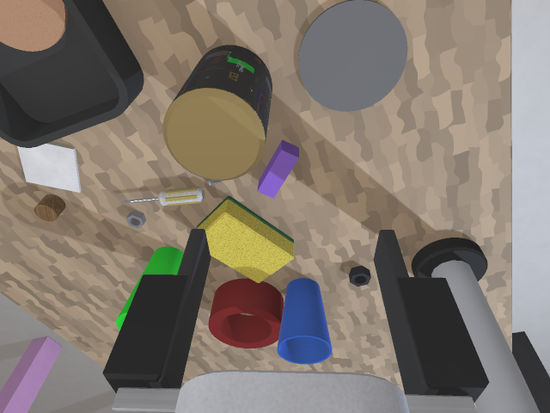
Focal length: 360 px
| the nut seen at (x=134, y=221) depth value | 45.3 cm |
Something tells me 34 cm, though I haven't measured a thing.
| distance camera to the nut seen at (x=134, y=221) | 45.3 cm |
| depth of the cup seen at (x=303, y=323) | 44.7 cm |
